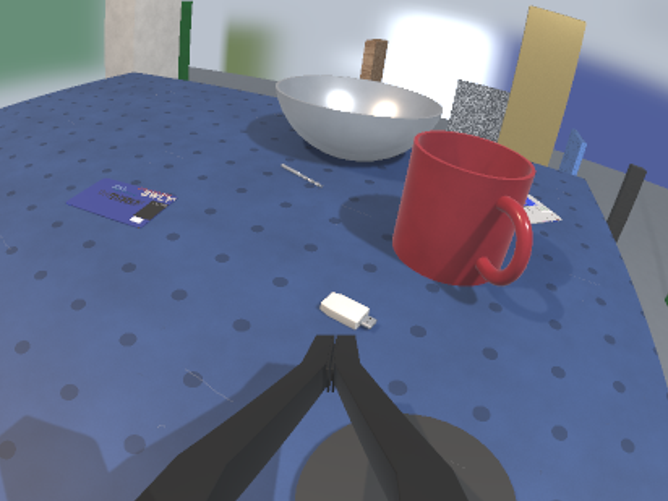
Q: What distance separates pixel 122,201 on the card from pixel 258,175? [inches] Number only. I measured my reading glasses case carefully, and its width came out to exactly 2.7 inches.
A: 5.1
